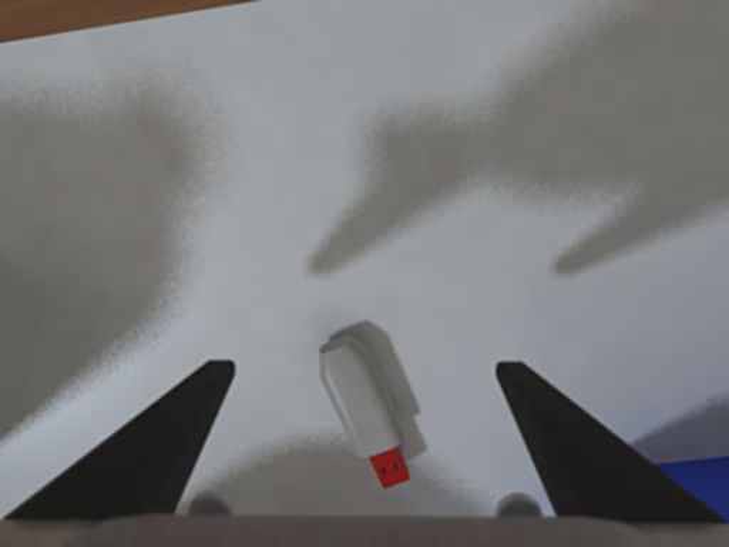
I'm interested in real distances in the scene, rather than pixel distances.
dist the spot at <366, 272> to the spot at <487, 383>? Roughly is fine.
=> About 2 inches.
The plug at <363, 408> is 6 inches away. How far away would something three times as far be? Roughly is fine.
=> It works out to 18 inches.
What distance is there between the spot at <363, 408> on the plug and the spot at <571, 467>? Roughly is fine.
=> 3 inches
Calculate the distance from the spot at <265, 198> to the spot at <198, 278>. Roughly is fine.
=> I get 1 inch.
